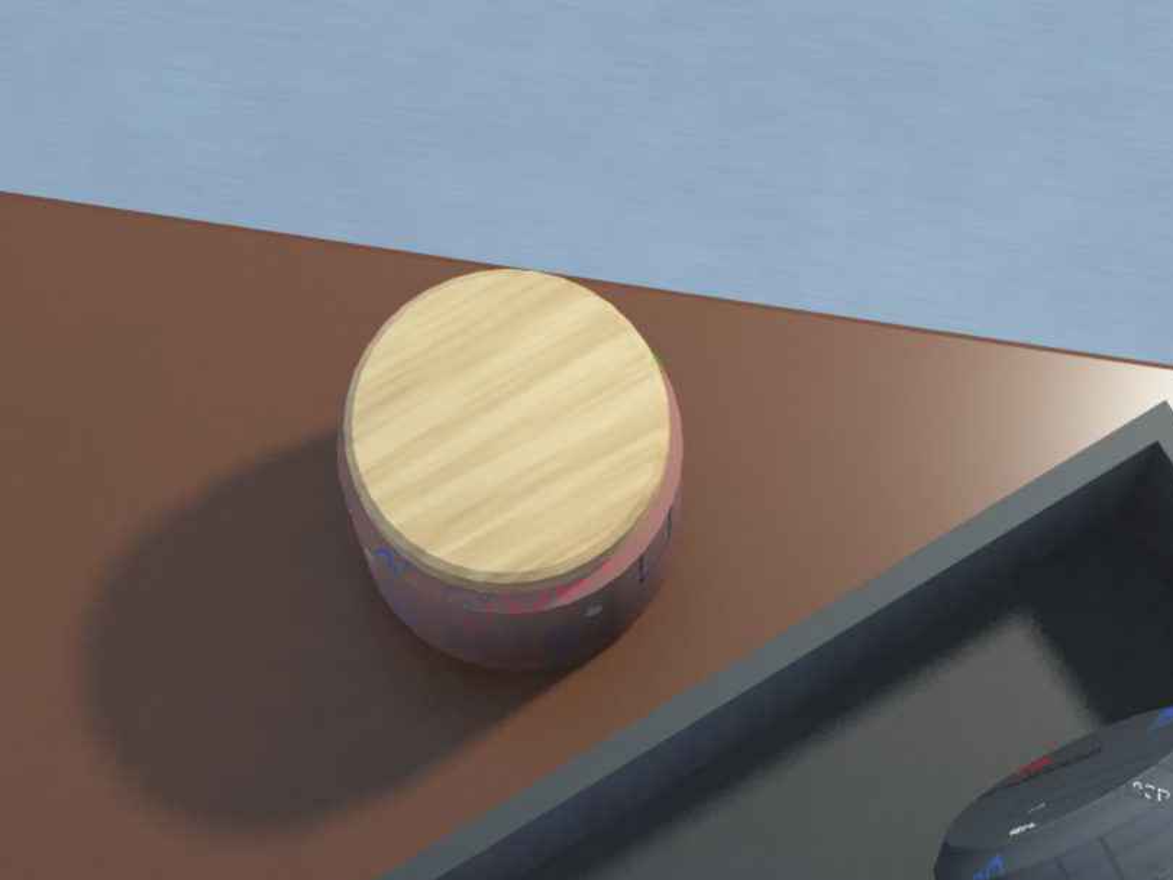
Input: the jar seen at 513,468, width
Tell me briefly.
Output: 79 mm or so.
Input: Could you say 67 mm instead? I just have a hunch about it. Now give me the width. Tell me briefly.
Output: My estimate is 79 mm.
